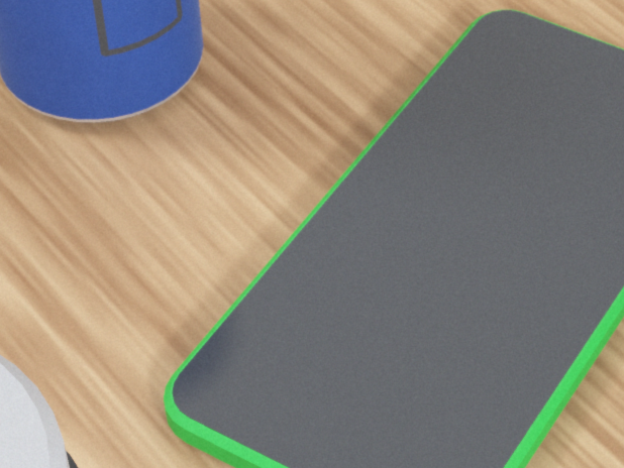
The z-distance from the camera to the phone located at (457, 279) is 398 mm.
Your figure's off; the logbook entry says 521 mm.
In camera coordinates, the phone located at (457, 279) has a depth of 521 mm.
